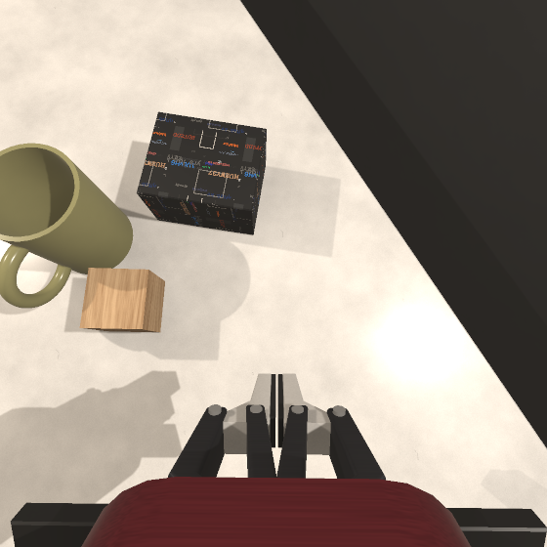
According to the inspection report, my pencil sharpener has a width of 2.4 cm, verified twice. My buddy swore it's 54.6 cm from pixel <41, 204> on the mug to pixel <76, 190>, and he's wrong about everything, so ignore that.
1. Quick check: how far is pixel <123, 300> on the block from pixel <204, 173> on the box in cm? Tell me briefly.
Estimated: 10.9 cm.
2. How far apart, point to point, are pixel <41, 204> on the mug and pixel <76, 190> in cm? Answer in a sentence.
My estimate is 7.9 cm.
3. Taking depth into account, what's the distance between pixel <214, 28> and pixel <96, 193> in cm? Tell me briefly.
Somewhere around 23.6 cm.
